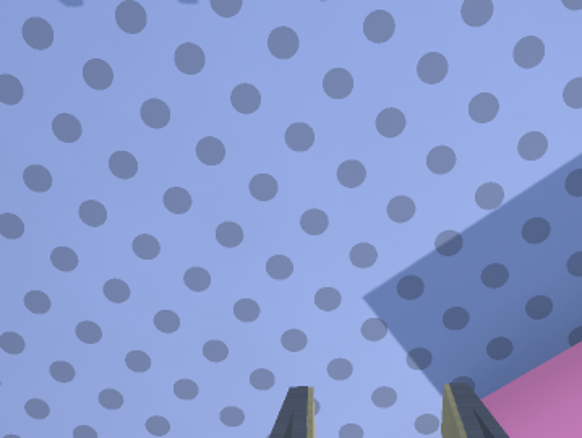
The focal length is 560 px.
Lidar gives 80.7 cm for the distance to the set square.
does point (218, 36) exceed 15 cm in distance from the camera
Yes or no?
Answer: Yes.
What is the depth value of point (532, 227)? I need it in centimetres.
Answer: 20.6
